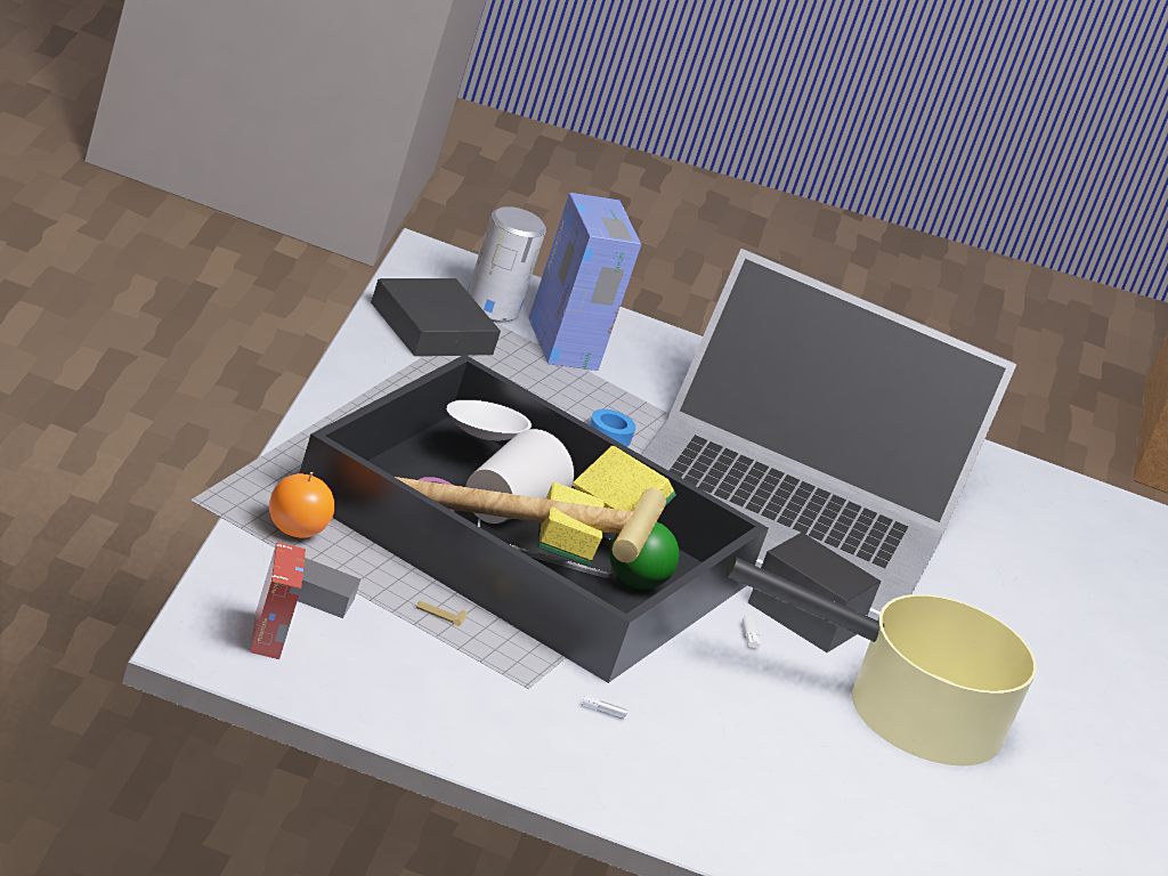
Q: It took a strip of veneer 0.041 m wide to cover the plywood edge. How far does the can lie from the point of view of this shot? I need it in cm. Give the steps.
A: Real span ~ 13.1 cm
Endpoints: (488, 317), (523, 209)
Apparent span = sqrt((523 - 488)**2 + (317 - 209)**2) = 114 px
Focal length ~ 3580 px
Depth = focal length * real span / apparent span = 3580 * 13.1 / 114 = 411.4 cm
